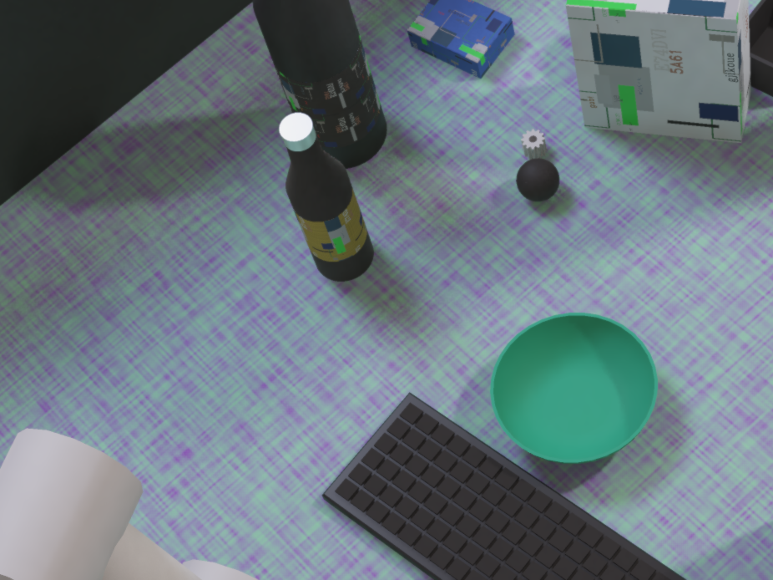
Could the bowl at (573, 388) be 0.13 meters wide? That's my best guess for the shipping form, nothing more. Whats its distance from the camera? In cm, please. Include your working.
True size: about 15.2 cm
Edges: (490, 388), (657, 388)
Size in pixels = 657 - 490 = 167 px
Focal length: about 2010 px
Distance = focal length * true size / size in pixels = 2010 * 15.2 / 167 = 182.9 cm
